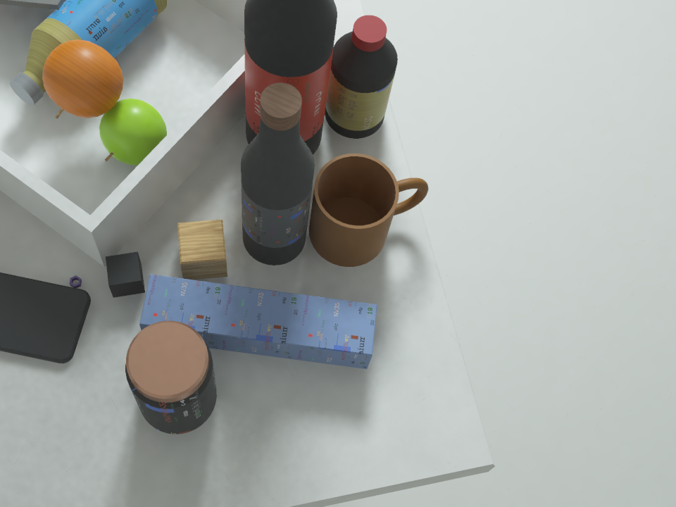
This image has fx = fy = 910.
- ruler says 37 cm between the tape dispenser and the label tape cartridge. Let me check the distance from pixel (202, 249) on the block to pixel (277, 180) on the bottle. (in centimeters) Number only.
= 13.1
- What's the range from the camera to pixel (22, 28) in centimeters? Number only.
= 93.2
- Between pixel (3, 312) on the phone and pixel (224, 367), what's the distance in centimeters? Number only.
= 20.3
